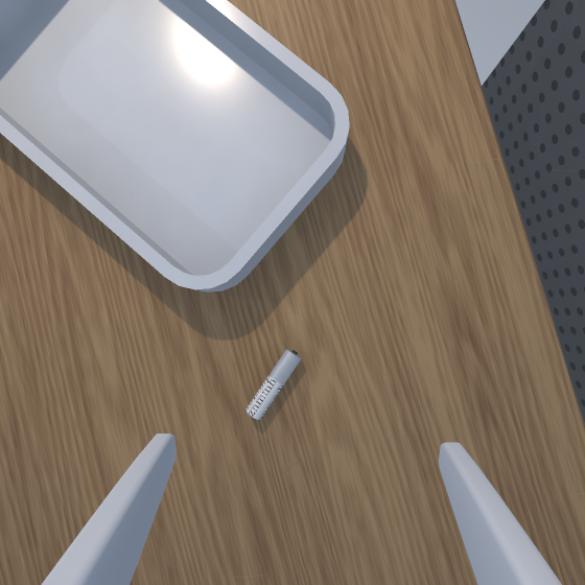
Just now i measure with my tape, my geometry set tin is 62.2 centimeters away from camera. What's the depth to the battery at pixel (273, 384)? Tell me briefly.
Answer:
Along the camera's viewing axis, the battery at pixel (273, 384) is 24.2 centimeters out.
